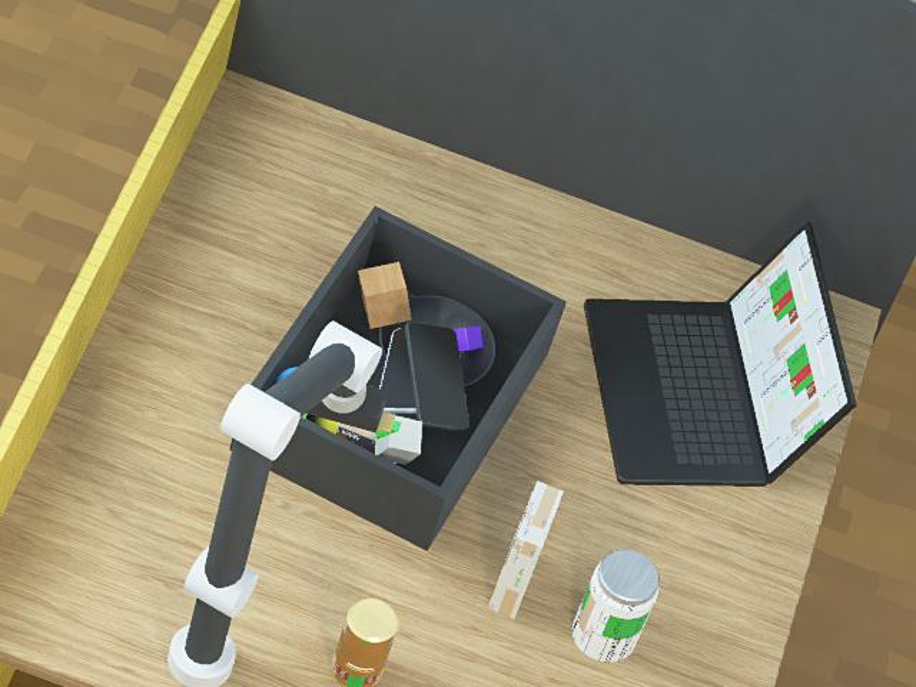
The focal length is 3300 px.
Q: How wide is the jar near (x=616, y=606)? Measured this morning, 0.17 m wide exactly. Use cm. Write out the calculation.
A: Physical size = 17.0 cm (from the question)
So the width is 17.0 cm.
